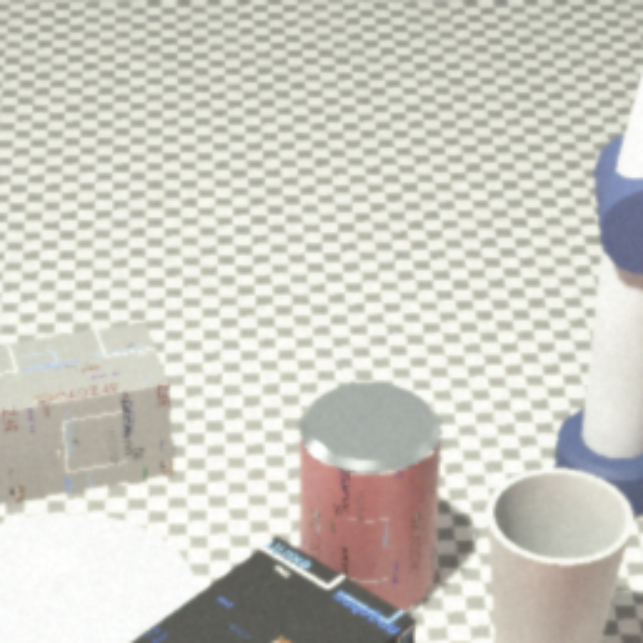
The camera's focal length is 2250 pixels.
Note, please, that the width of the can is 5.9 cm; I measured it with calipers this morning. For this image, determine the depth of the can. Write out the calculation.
True size: about 5.9 cm (as stated)
Opposite edges: (297, 491), (437, 499)
Size in pixels = sqrt((437 - 297)^2 + (499 - 491)^2) = 140 px
Distance from the camera = focal length * true size / size in pixels = 2250 * 5.9 / 140 = 94.8 cm
